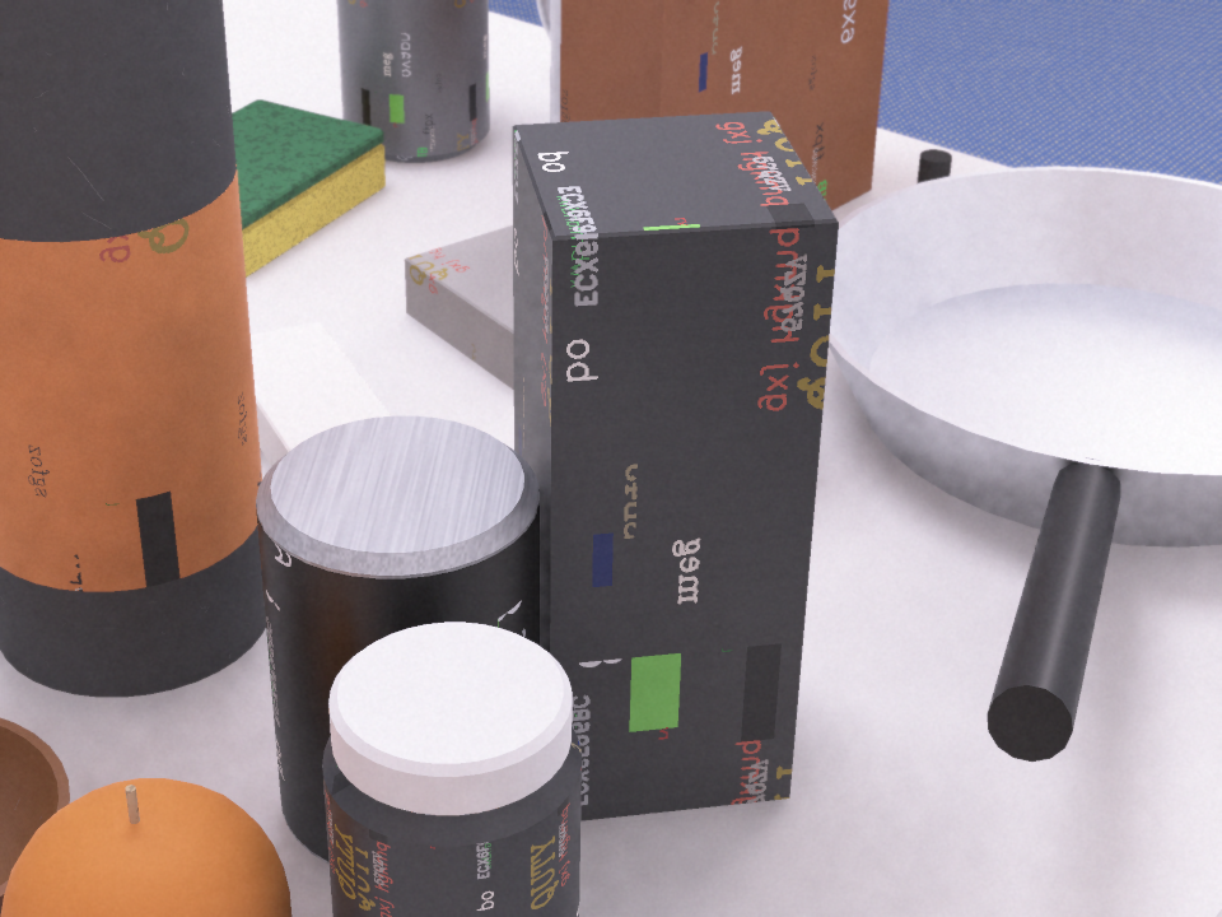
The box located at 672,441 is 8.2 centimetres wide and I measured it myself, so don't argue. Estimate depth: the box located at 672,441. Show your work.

Actual size = 8.2 cm (given)
Edges: (530, 466), (817, 465)
Apparent size = sqrt((817 - 530)**2 + (466 - 465)**2) = 287 px
Focal length ~ 2100 px
Depth = focal length * actual size / apparent size = 2100 * 8.2 / 287 = 60.0 cm
